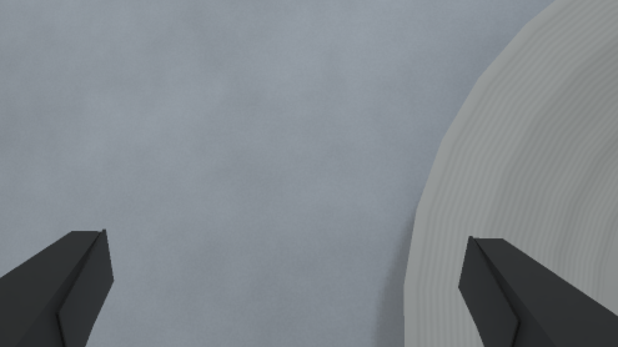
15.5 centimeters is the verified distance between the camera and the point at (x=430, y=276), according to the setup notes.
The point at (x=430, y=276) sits 15.5 centimeters from the camera.
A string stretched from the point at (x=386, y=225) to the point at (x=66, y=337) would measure 11 centimeters.
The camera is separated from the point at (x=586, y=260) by 16 centimeters.
